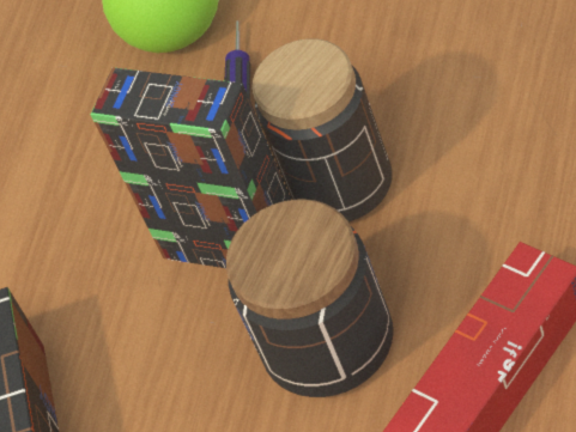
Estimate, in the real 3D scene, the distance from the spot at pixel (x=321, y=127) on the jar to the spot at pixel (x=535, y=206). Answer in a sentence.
In the real scene, the spot at pixel (x=321, y=127) on the jar and the spot at pixel (x=535, y=206) are separated by 0.16 m, point to point.

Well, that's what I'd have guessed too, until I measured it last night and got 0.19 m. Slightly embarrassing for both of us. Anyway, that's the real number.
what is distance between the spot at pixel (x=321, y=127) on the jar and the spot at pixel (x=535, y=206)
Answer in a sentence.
As the crow flies, the spot at pixel (x=321, y=127) on the jar to the spot at pixel (x=535, y=206) is 0.19 m.

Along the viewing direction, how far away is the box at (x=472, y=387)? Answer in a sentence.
In camera coordinates, the box at (x=472, y=387) has a depth of 1.62 m.

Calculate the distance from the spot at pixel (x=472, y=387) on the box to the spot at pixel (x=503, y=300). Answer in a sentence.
The spot at pixel (x=472, y=387) on the box and the spot at pixel (x=503, y=300) are 0.08 m apart.

